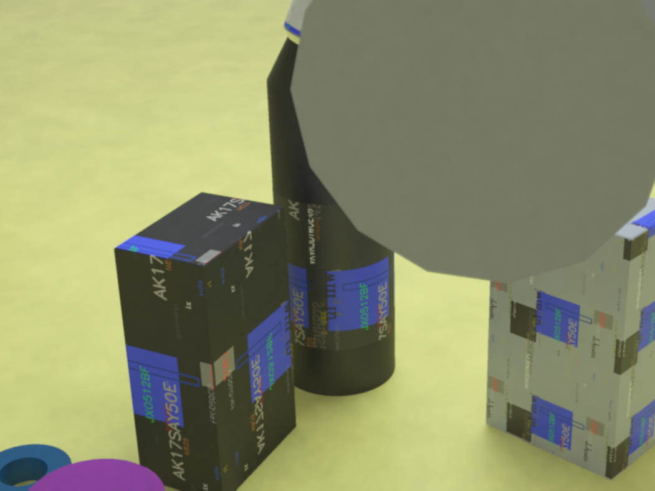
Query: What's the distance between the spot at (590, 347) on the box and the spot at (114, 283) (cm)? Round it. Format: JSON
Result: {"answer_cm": 48}
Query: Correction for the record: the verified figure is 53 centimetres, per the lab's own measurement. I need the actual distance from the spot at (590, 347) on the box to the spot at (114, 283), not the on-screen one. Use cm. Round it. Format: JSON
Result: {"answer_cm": 53}
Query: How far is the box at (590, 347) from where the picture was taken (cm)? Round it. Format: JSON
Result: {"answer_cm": 83}
